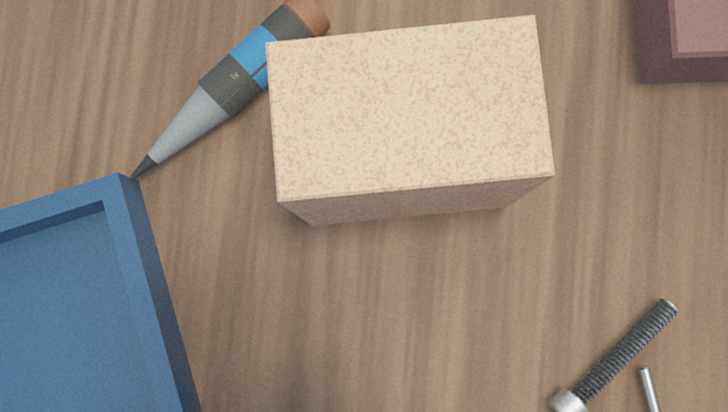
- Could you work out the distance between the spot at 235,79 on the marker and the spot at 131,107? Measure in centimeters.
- About 4.9 cm.
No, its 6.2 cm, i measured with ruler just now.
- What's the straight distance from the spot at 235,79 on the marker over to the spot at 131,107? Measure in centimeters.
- 6.2 cm.
